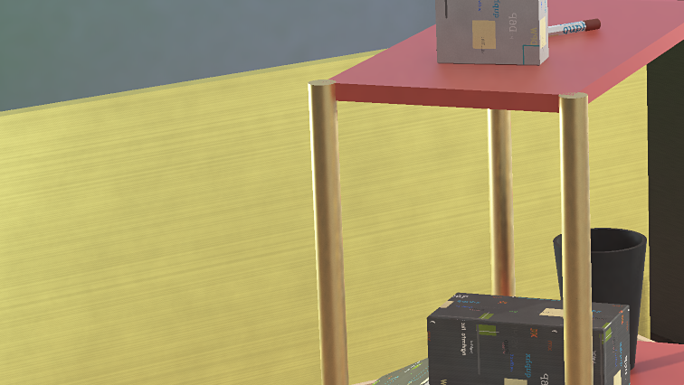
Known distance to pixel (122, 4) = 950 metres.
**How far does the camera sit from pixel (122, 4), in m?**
I think there's been a mix-up: it looks like 6.35 metres, not 950 metres.

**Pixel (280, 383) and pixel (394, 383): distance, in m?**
0.46 metres.

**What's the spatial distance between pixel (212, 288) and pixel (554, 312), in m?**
1.02 metres.

